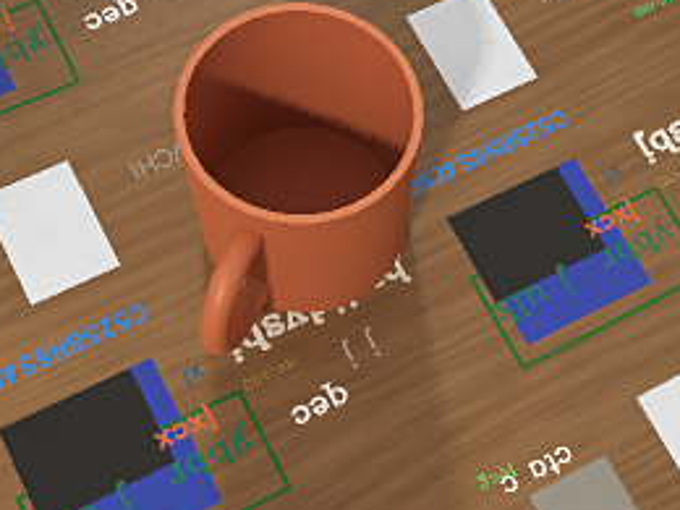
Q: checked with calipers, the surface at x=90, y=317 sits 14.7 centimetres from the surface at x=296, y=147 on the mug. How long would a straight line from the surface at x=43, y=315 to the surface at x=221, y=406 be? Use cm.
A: 10.7 centimeters
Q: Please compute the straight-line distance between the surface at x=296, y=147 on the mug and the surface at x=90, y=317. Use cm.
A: 14.7 centimeters
